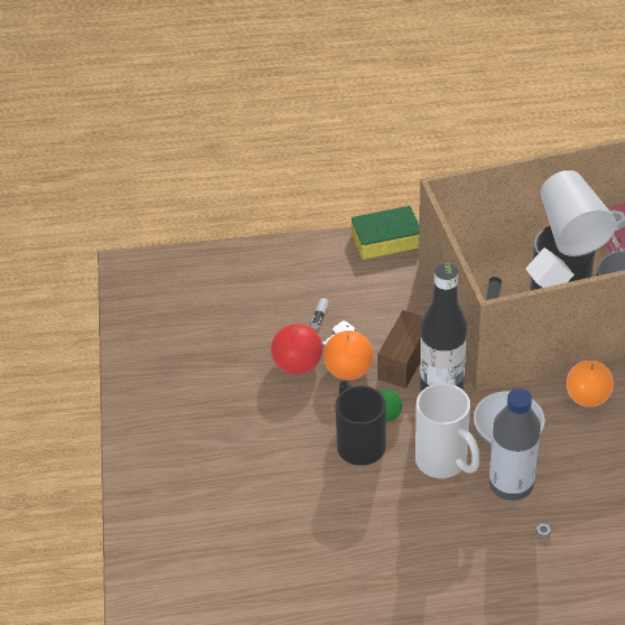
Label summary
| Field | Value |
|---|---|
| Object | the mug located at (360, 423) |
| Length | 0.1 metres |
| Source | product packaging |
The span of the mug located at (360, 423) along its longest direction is 0.1 metres.
